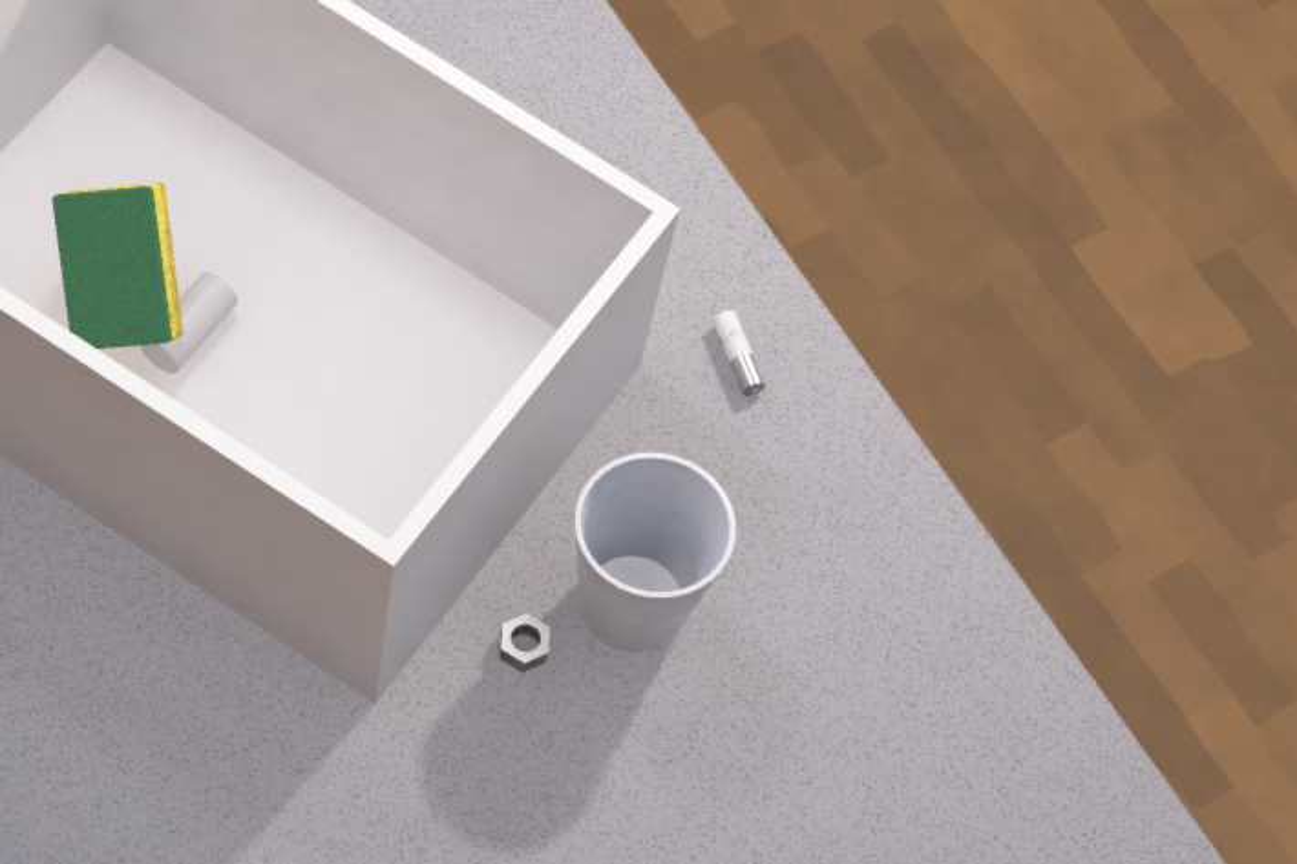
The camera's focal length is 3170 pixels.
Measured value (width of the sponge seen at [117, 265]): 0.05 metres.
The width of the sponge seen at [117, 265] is 0.05 metres.
